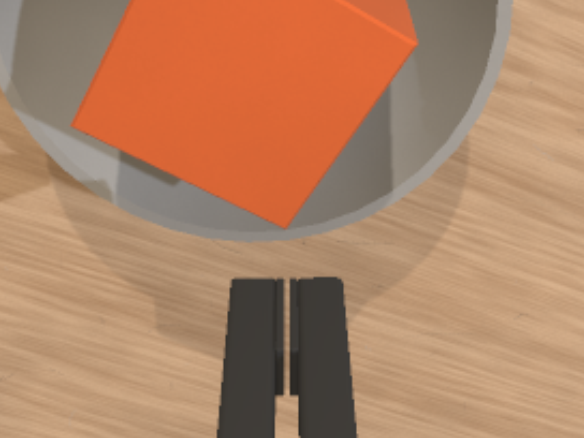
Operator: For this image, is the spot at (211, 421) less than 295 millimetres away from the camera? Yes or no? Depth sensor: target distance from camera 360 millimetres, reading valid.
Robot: No
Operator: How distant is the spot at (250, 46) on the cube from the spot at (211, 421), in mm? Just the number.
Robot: 221
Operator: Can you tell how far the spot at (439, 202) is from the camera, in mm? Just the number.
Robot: 291
